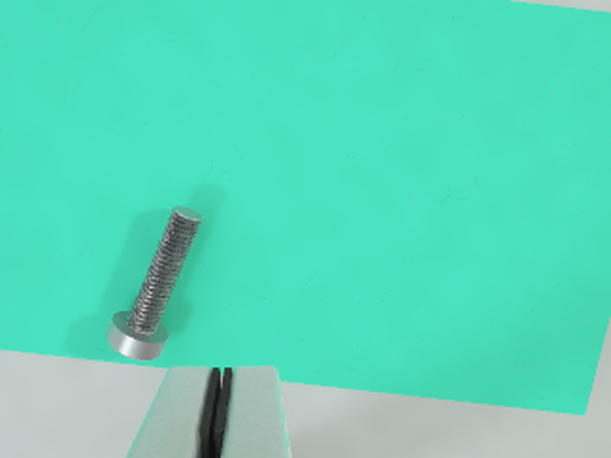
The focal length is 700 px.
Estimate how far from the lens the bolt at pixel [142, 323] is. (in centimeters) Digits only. 44
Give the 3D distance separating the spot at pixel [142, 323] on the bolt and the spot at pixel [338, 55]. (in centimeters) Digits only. 20.6
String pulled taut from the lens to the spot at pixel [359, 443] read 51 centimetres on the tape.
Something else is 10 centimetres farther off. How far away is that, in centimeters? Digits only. 61
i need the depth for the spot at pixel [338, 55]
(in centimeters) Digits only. 43.3
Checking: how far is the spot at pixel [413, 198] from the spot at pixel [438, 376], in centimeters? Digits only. 12.9
